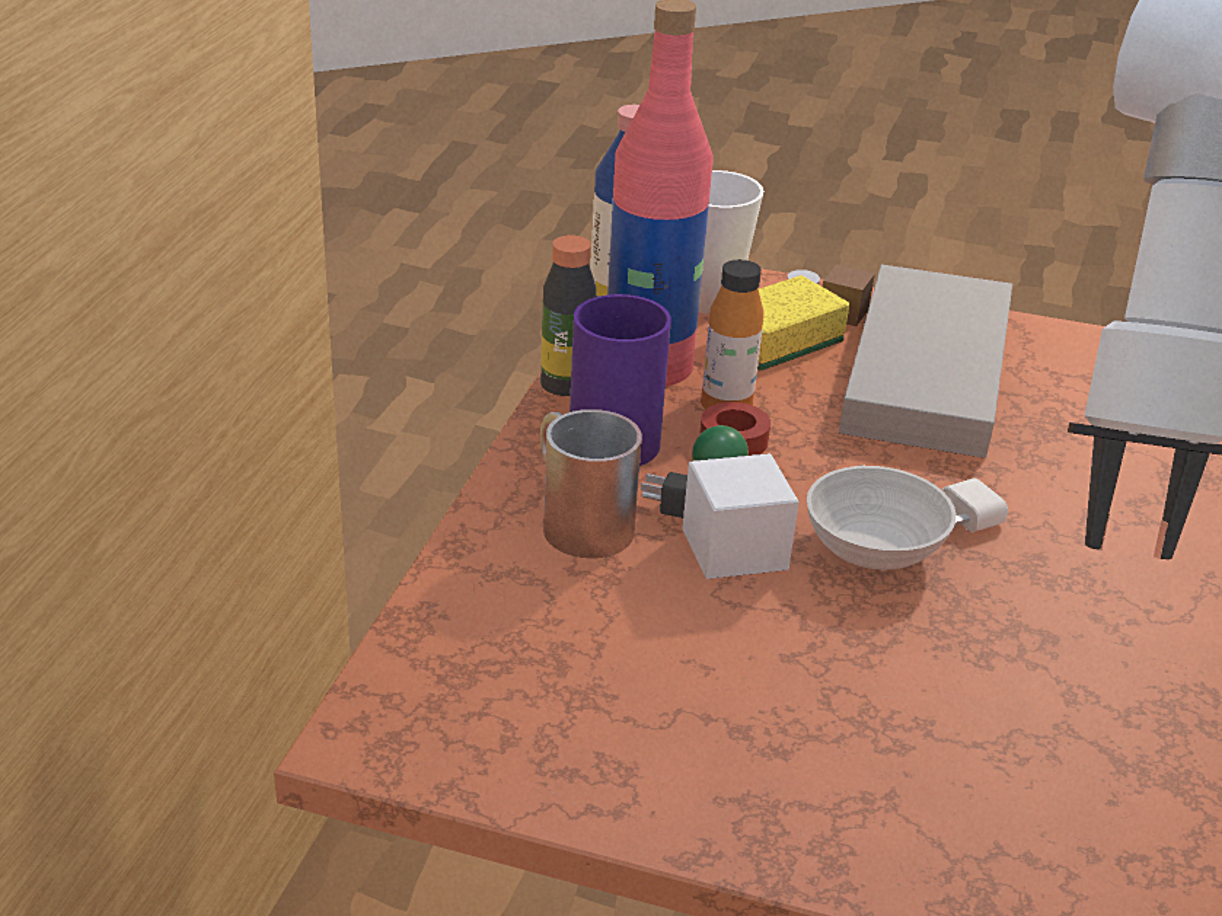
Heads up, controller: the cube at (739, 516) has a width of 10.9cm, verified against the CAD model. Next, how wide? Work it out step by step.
Real size = 10.9 cm, as given
No estimate is needed, so the answer is 10.9 cm.
